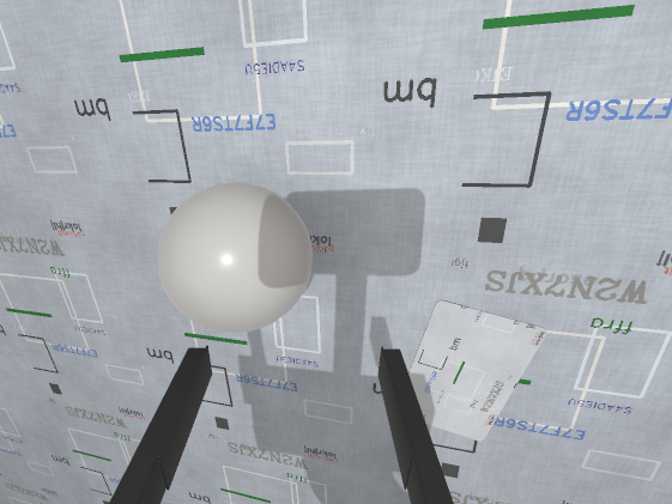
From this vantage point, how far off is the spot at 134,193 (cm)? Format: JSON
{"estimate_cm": 18.4}

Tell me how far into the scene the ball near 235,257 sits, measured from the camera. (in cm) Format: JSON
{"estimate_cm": 11.4}

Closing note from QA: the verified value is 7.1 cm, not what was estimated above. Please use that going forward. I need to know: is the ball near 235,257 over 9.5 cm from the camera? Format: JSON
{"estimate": false}

